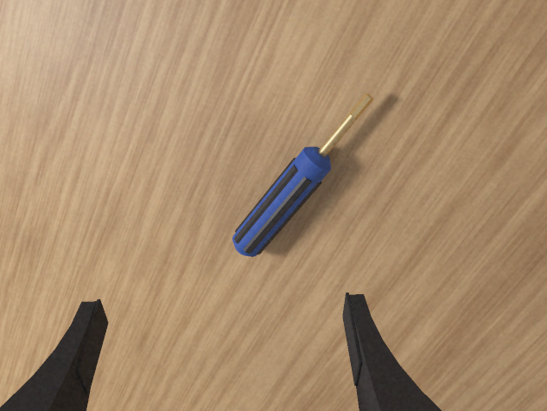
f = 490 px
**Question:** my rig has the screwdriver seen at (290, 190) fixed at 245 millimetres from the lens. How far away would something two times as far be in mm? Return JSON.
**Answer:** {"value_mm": 490}

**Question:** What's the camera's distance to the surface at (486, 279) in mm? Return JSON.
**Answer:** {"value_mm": 245}

